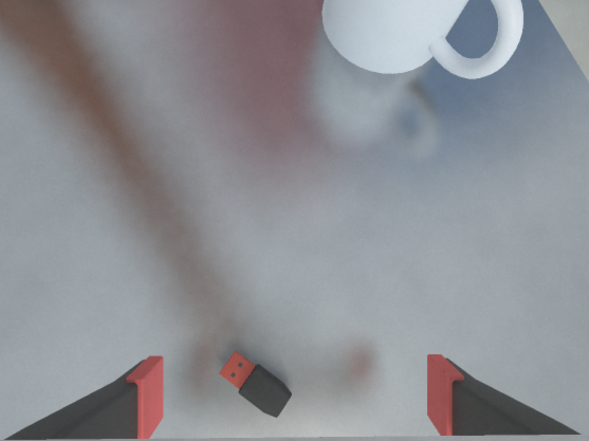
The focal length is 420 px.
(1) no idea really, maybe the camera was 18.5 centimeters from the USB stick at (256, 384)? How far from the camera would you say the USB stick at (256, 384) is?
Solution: 19 centimeters.
